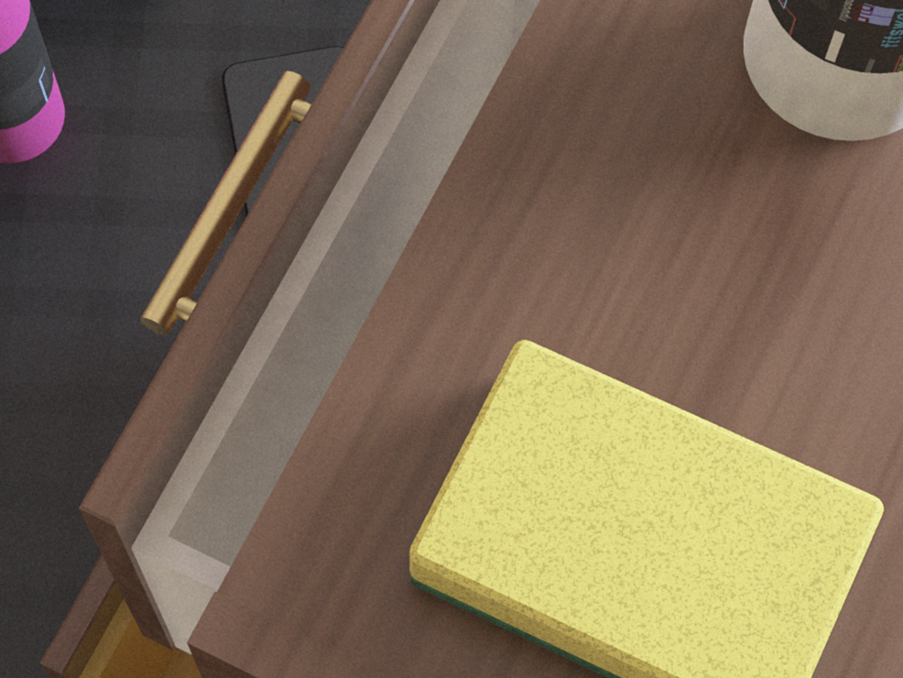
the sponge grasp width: 7.2cm
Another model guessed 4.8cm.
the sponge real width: 7.2cm
